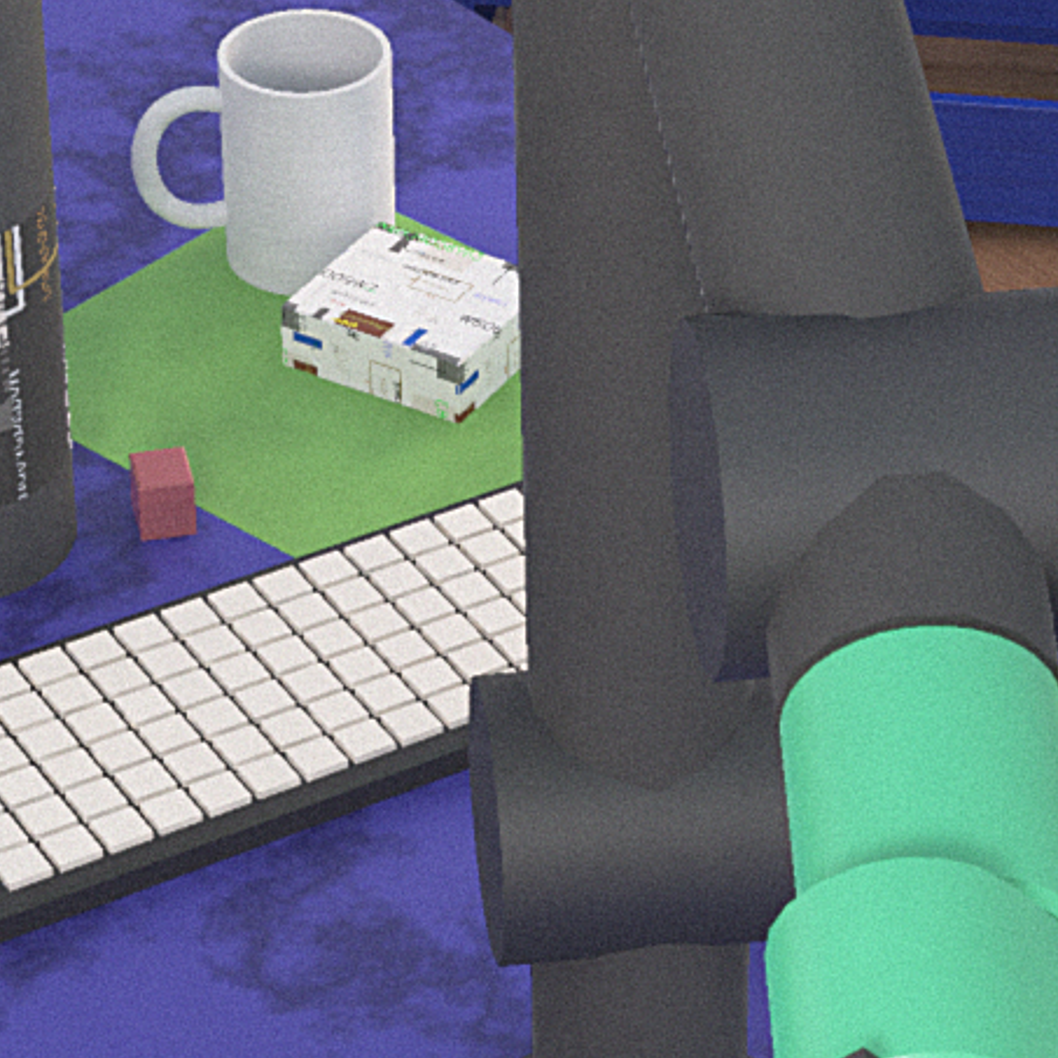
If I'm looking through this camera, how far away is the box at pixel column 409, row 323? 1.99 m.
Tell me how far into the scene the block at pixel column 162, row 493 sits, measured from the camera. 1.91 m.
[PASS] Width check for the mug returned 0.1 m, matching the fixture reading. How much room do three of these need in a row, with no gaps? 0.3 m.
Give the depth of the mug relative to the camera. 2.01 m.
